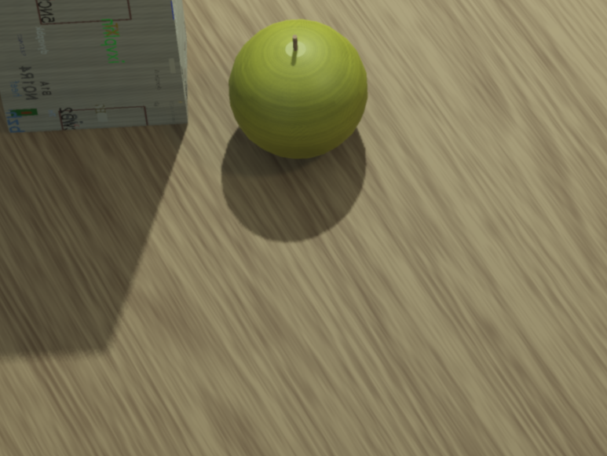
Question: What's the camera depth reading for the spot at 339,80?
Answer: around 1.22 metres

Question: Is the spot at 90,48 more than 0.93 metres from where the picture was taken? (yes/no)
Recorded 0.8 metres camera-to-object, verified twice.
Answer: no

